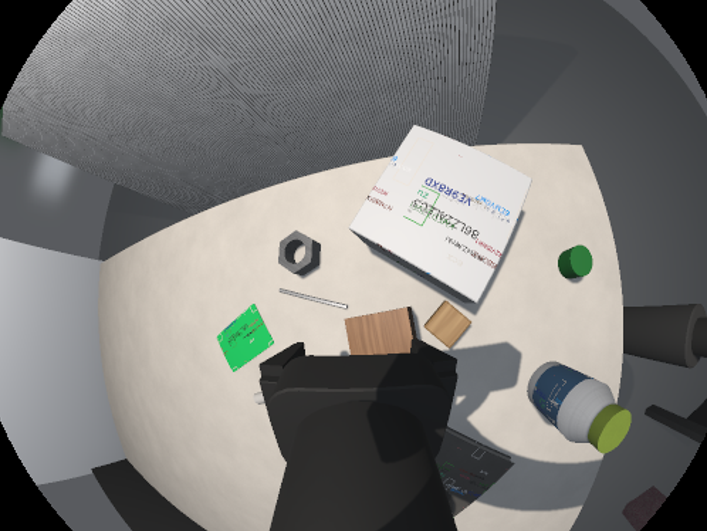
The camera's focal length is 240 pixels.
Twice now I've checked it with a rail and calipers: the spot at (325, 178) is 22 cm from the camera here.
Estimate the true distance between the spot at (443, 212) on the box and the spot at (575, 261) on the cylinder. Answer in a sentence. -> A string stretched from the spot at (443, 212) on the box to the spot at (575, 261) on the cylinder would measure 11.5 cm.
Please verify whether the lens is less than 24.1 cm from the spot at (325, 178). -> yep
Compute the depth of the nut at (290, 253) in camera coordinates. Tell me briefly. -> The depth of the nut at (290, 253) is 21 cm.
